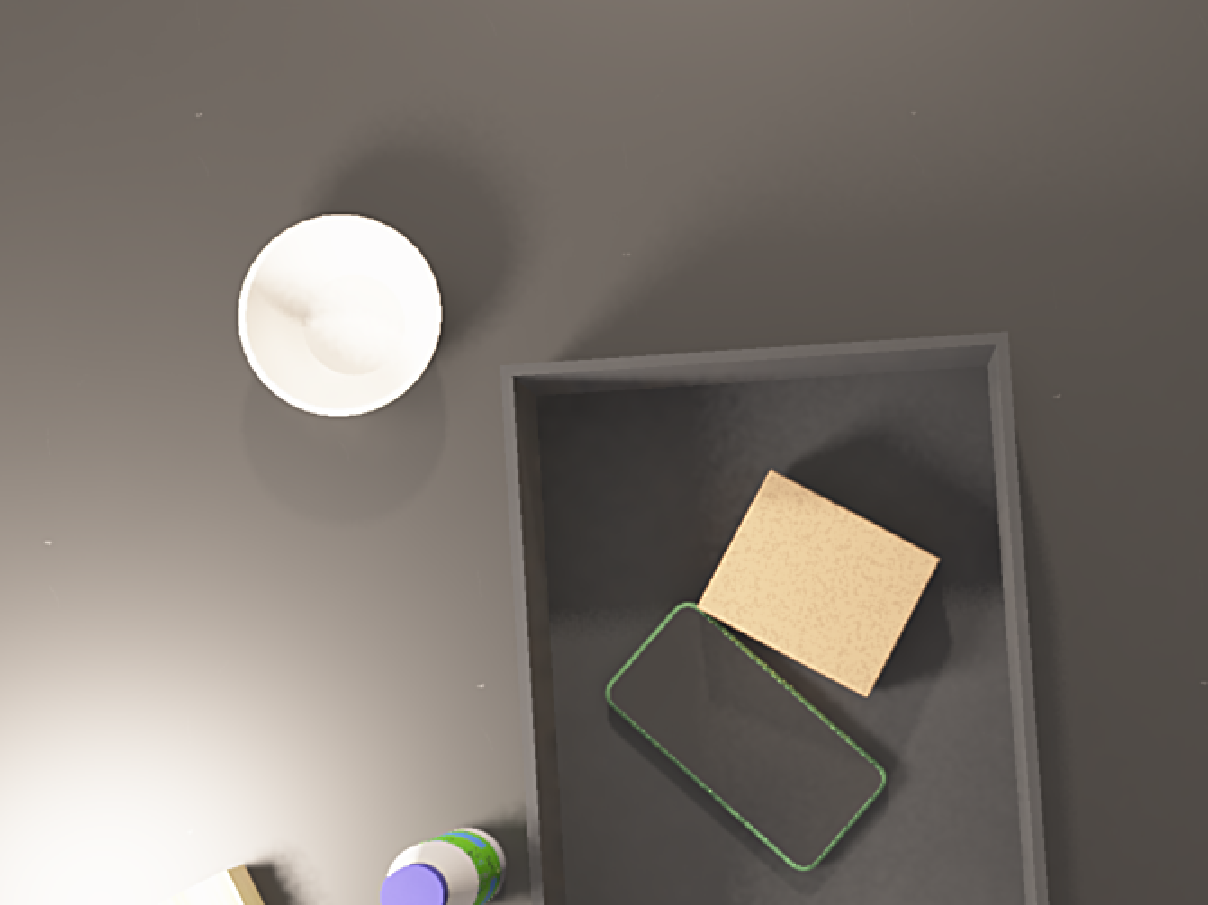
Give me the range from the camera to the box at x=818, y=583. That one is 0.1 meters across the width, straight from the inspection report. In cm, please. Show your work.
Physical size = 10.0 cm (as stated)
Endpoints: (735, 539), (902, 627)
Apparent size = √((902 − 735)² + (627 − 539)²) = 189 px
Focal length ≈ 1930 px
Distance from the camera = focal length × physical size ÷ apparent size = 1930 × 10.0 ÷ 189 = 102.1 cm
